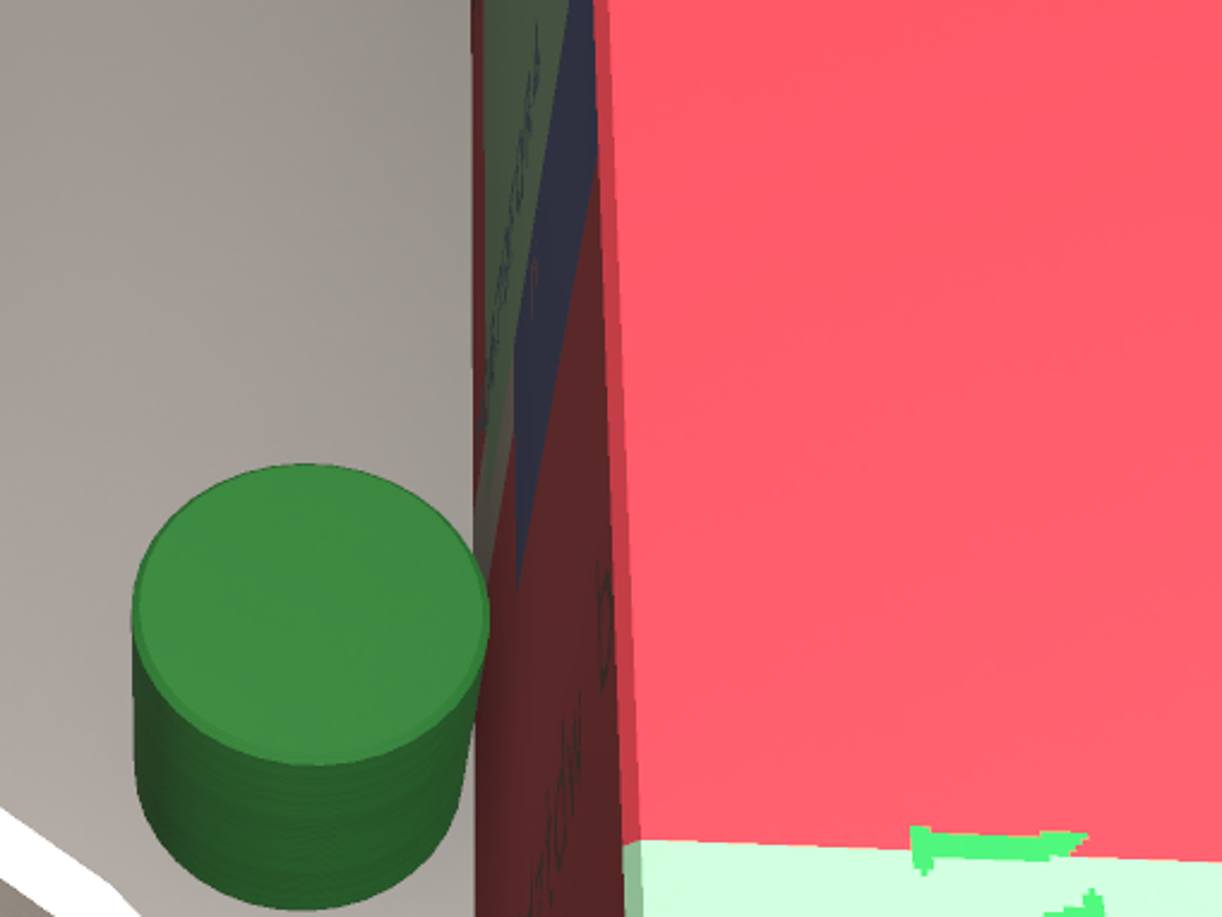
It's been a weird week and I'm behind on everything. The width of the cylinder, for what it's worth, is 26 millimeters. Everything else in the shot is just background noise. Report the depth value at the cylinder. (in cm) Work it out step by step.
Actual size = 2.6 cm (as stated)
Endpoints: (133, 687), (478, 687)
Size in the image = 478 - 133 = 345 px
Focal length ≈ 2950 px
Depth = focal length * actual size / size in the image = 2950 * 2.6 / 345 = 22.2 cm
